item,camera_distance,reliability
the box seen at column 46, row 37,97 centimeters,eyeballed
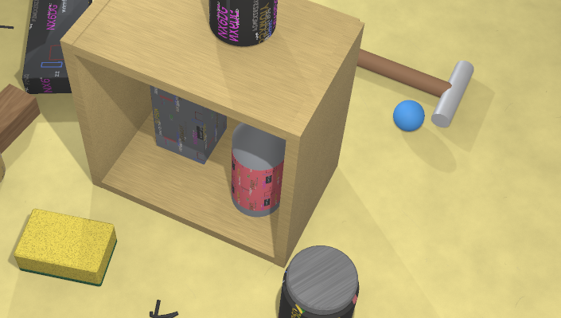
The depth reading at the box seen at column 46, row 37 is 118.1 centimeters.
